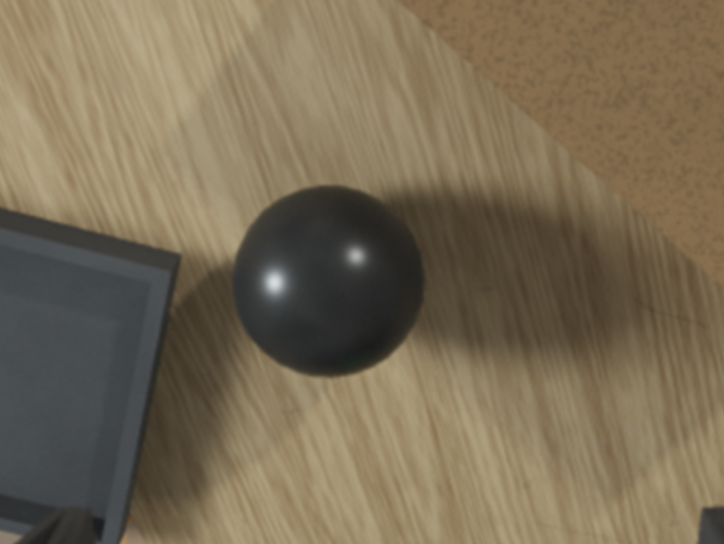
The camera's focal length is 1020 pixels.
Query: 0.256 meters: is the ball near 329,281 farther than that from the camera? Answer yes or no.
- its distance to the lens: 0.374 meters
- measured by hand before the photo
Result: Yes.
